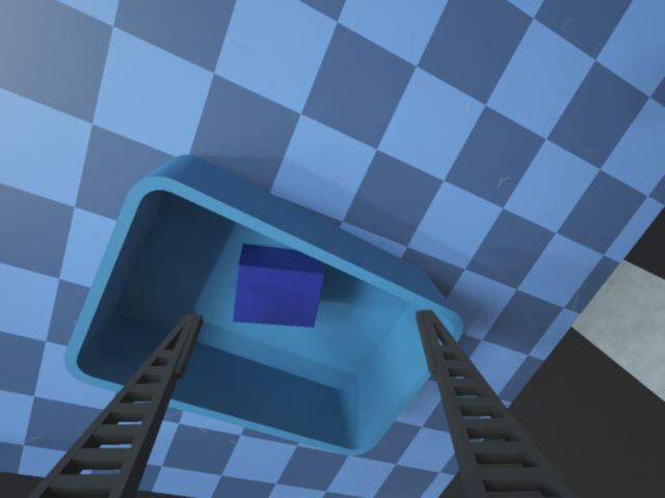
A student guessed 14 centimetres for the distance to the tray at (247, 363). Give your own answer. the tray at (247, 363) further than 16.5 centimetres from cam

Yes

